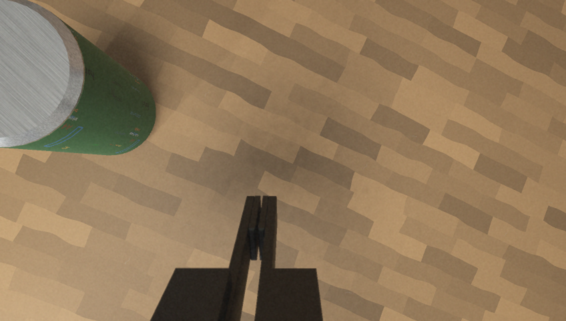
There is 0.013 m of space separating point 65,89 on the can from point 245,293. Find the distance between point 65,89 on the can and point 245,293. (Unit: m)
I think there's been a mix-up: it looks like 0.205 m, not 0.013 m.

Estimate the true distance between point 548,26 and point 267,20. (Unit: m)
0.295 m

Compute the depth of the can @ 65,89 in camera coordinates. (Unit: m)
0.131 m

